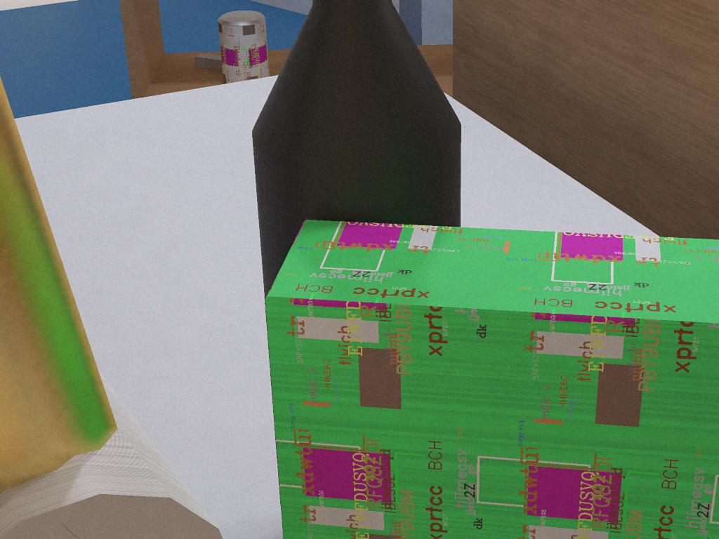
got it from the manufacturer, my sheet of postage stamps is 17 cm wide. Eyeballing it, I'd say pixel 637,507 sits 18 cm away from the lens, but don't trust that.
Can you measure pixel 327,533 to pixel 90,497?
Straight line: 17.5 cm.
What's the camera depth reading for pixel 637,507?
Estimated at 44.2 cm.
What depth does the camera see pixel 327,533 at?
Estimated at 47.4 cm.
